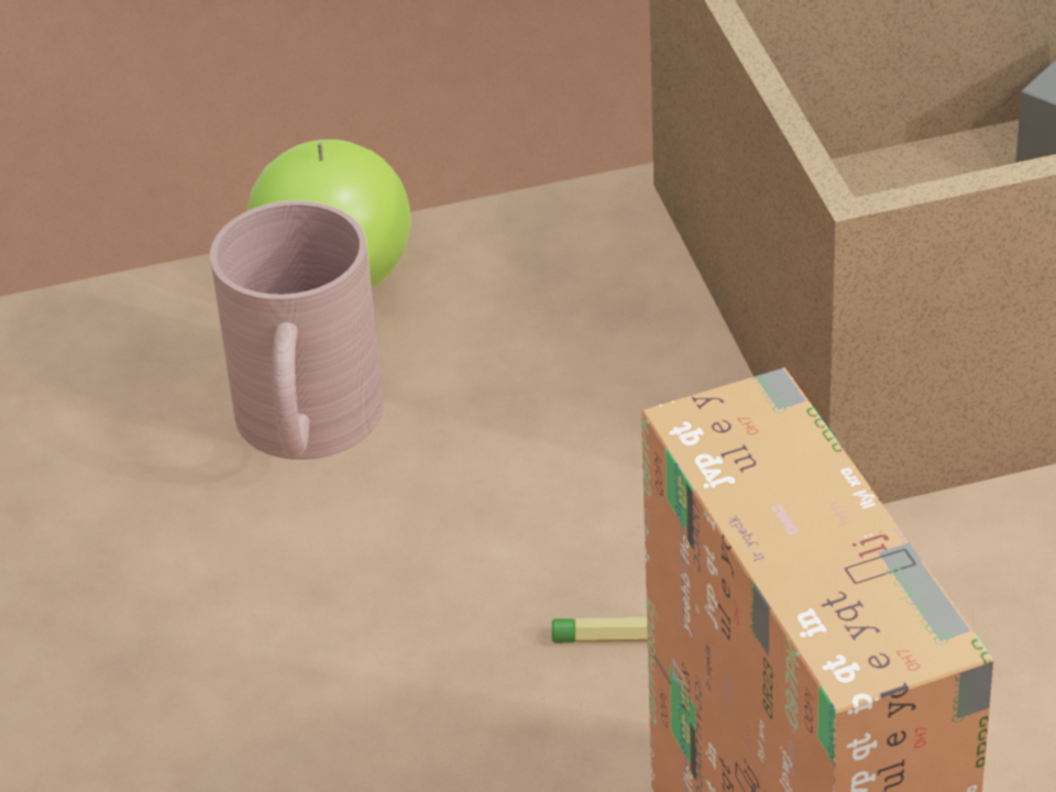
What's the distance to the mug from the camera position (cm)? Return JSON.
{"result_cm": 131.4}
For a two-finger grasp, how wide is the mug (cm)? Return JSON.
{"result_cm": 6.9}
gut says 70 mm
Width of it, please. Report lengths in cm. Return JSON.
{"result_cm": 6.9}
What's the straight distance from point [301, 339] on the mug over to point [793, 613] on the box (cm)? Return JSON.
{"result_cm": 39.5}
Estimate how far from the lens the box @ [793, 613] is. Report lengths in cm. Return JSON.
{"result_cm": 98.3}
